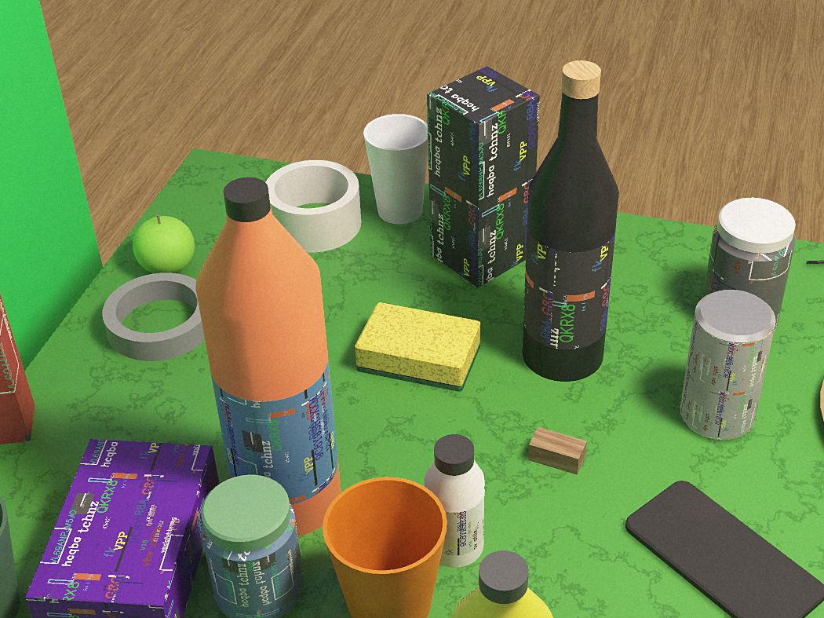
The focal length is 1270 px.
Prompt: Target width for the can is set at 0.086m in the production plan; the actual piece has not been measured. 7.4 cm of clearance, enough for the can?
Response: Yep.

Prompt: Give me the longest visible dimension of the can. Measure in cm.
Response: 13.2 cm.

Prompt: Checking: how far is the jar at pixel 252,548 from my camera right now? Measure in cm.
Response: 90.3 cm.

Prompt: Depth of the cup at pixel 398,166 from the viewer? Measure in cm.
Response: 128.5 cm.

